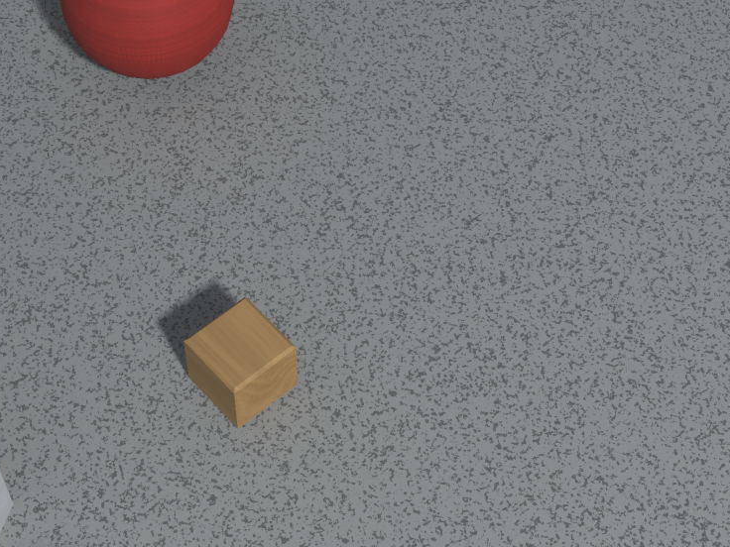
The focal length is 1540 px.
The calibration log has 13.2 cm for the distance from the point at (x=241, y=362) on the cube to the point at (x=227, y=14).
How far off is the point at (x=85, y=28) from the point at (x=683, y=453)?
Approximately 23.1 cm
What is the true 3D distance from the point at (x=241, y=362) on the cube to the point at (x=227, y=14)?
13.2 cm
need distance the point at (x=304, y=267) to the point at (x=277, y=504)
Approximately 8.3 cm
